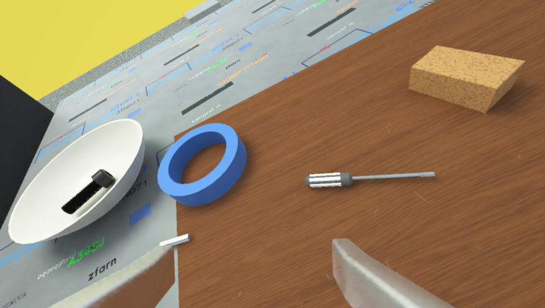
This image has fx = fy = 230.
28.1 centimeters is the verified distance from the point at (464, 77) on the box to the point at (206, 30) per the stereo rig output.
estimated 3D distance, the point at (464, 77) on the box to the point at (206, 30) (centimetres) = 28.1
